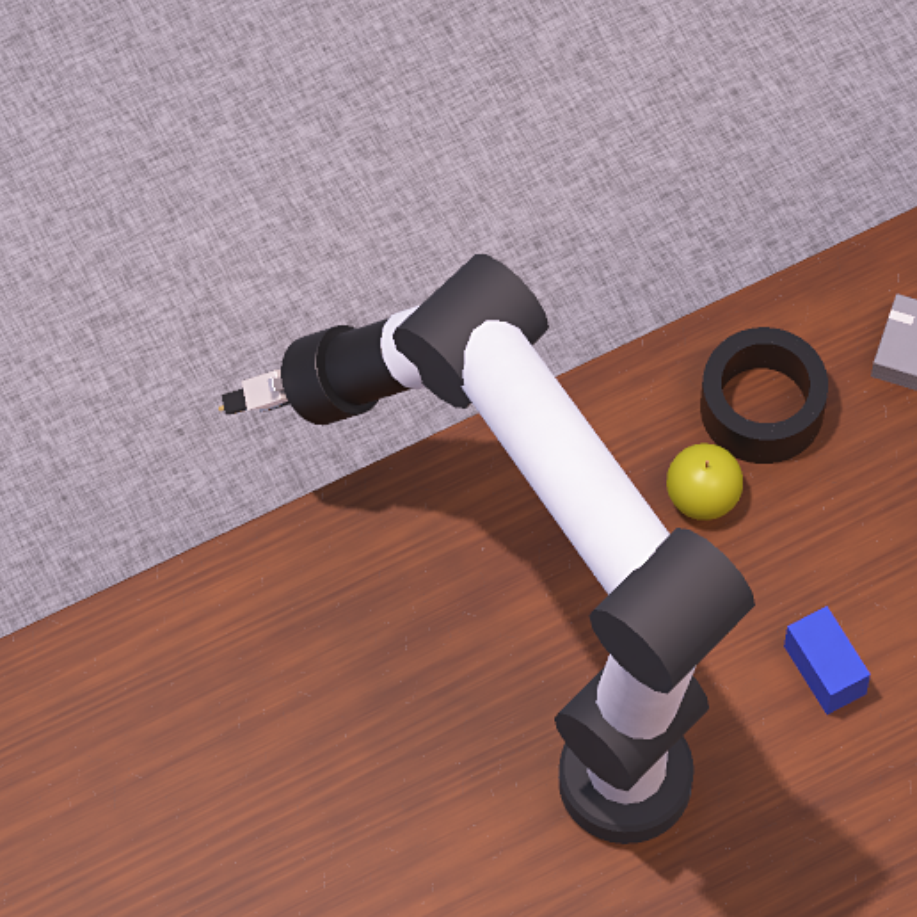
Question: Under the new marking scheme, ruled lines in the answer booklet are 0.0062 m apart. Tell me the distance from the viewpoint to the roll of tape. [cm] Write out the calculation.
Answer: Physical size ≈ 10.8 cm
Edges: (701, 395), (827, 395)
Size in the image = 827 - 701 = 126 px
Focal length ≈ 4480 px
Distance from the camera = focal length · physical size / size in the image = 4480 · 10.8 / 126 = 384.0 cm
